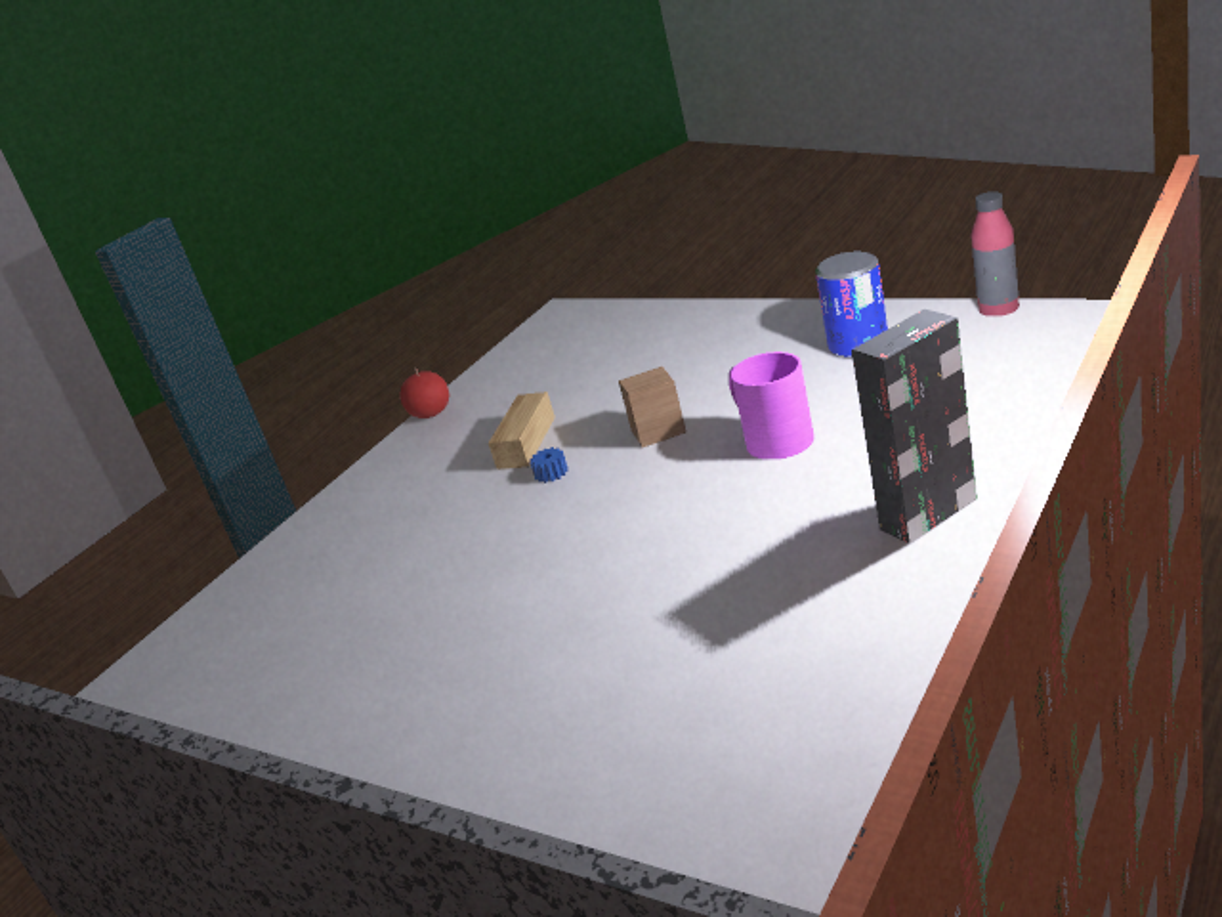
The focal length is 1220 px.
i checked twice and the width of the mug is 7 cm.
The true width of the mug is 7 cm.
